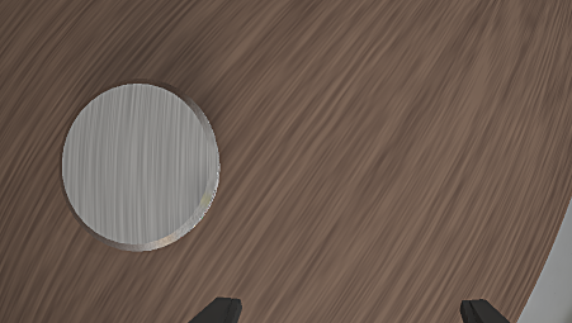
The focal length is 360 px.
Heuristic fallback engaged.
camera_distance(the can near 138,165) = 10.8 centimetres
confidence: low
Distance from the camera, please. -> The depth is 16.3 centimetres.
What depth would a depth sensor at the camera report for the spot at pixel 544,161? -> 24.4 centimetres.
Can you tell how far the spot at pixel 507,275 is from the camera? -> I'd say 22.9 centimetres.
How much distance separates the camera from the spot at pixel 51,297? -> Roughly 17.9 centimetres.
